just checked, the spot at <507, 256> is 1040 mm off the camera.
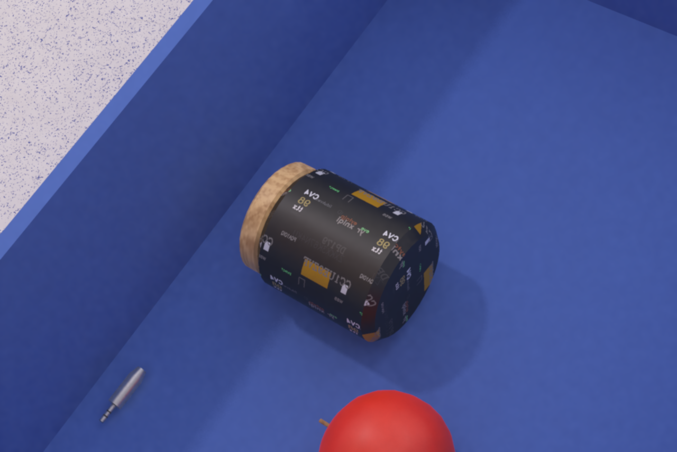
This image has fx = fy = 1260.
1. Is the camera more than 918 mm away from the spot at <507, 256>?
Yes.
